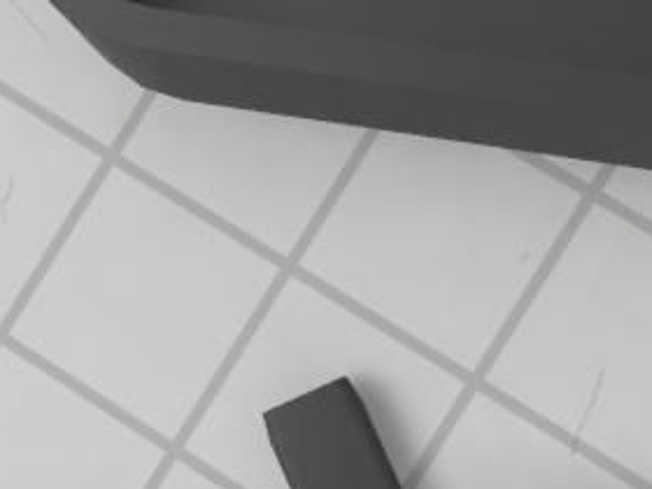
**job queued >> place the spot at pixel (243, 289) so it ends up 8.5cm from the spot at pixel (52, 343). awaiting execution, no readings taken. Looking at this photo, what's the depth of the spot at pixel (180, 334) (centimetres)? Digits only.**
17.7

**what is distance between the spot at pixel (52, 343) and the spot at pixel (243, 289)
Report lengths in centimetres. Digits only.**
4.1

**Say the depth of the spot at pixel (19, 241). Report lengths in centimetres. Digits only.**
18.3

